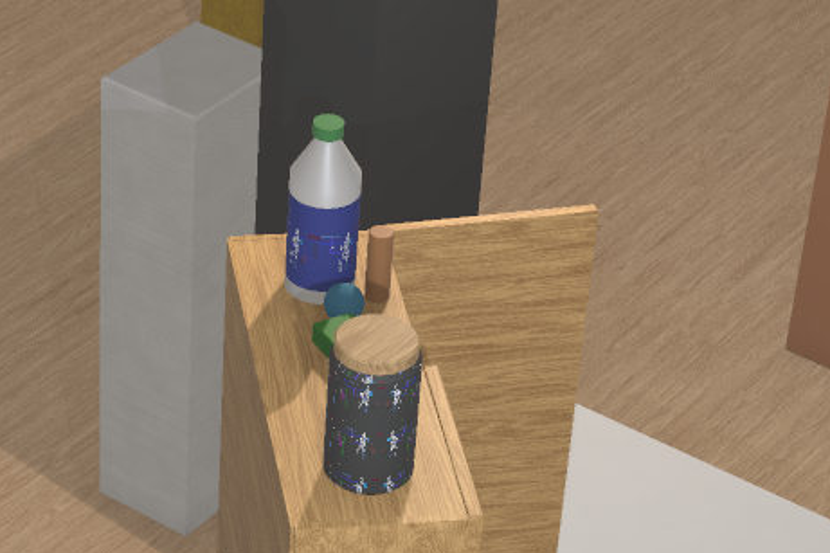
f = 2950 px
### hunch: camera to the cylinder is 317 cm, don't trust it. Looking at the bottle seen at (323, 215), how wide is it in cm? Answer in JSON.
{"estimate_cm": 7}

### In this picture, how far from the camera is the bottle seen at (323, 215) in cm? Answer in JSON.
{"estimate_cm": 283}

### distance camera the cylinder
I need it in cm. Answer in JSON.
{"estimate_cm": 287}

